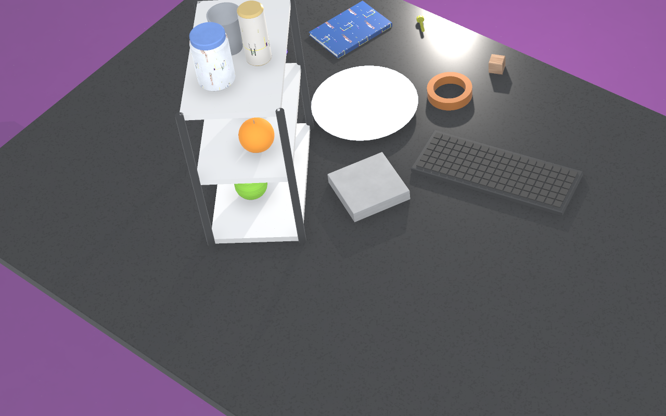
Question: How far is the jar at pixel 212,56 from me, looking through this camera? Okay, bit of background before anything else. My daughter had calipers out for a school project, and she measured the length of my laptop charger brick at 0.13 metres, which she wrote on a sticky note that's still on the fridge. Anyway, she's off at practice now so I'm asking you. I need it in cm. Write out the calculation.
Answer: Real size ≈ 13.9 cm
Edge pixels: (204, 22), (218, 90)
Apparent size = sqrt((218 - 204)^2 + (90 - 22)^2) = 69 px
Focal length ≈ 1370 px
Distance from the camera = focal length * real size / apparent size = 1370 * 13.9 / 69 = 276.0 cm
